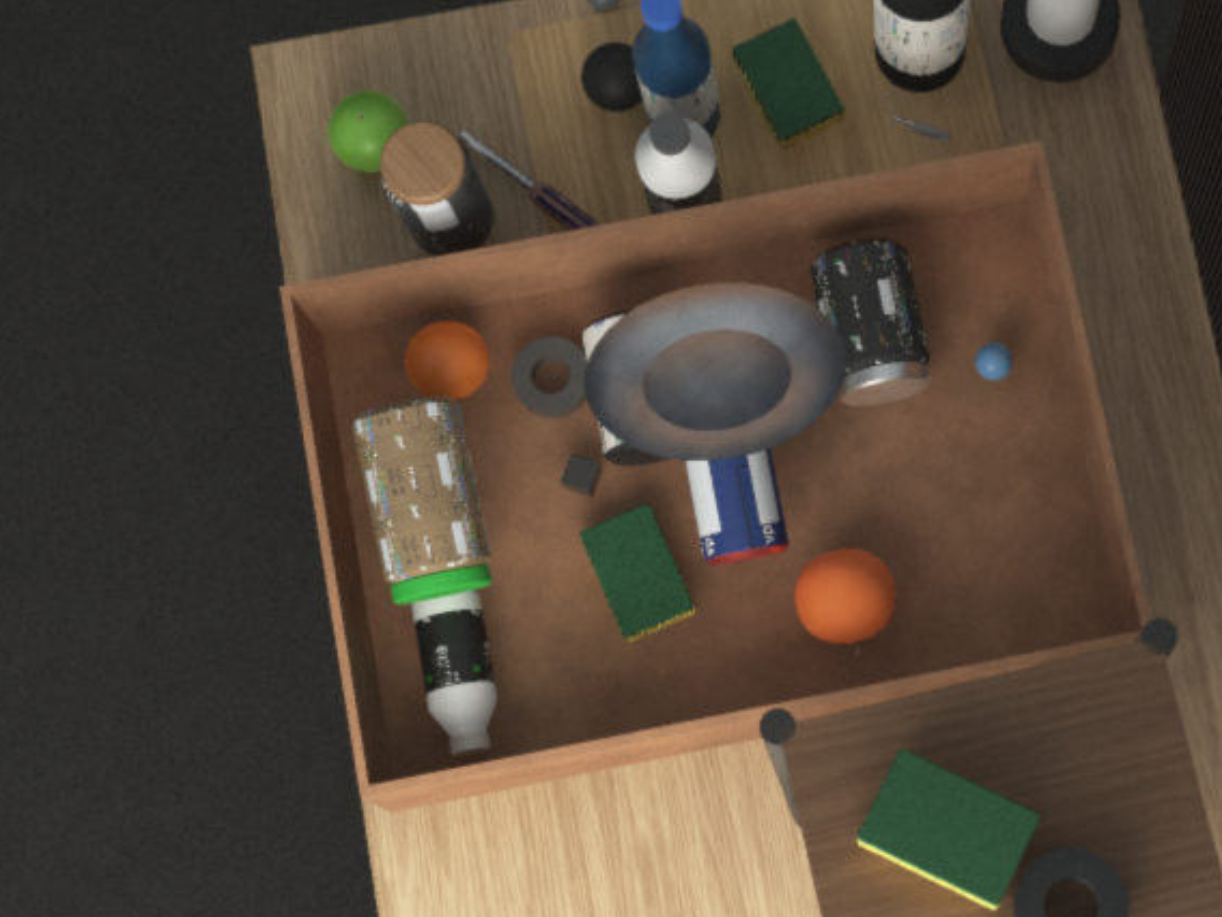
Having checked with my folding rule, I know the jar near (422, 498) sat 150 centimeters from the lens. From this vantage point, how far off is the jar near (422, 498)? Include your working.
Distance from the camera ≈ 150.0 cm (given)
There's nothing to calculate: the depth is 150.0 cm.
